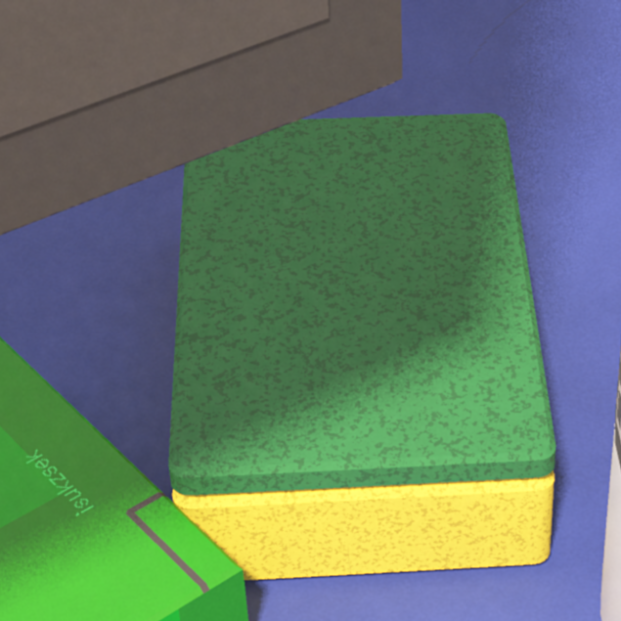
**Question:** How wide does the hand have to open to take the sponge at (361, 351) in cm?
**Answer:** 6.1

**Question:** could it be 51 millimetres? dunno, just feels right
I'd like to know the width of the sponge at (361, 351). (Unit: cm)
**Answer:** 6.1

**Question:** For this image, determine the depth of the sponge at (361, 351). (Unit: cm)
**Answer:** 32.2

